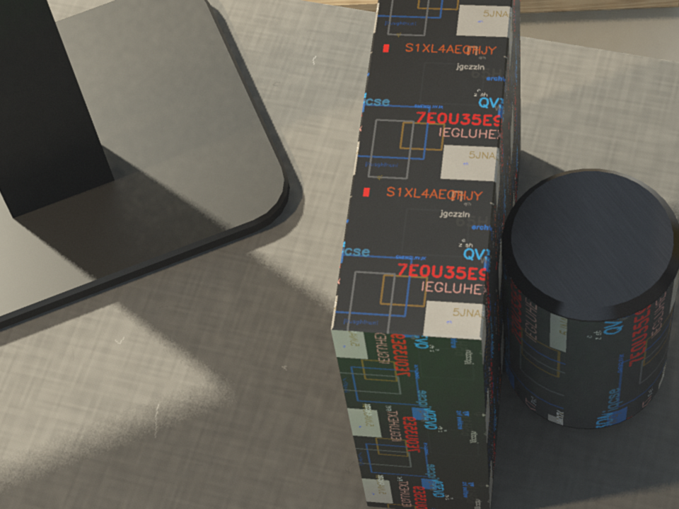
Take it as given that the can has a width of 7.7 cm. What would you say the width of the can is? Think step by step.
Actual span ≈ 7.7 cm (given)
No estimate is needed, so the answer is 7.7 cm.
